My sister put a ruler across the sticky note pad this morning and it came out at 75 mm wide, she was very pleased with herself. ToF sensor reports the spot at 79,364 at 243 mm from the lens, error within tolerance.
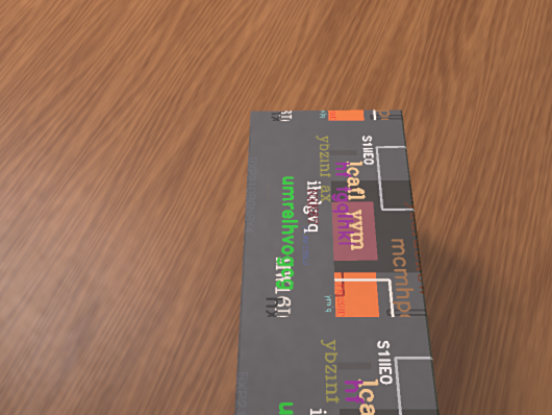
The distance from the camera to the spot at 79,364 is 243 mm.
